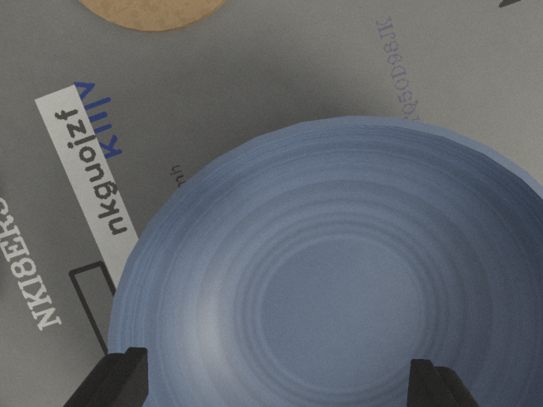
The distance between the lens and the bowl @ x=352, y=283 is 0.206 meters.
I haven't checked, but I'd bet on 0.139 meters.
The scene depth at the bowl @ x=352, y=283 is 0.206 meters.
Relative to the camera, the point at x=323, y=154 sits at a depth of 0.172 meters.
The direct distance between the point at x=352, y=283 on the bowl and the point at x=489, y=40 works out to 0.127 meters.
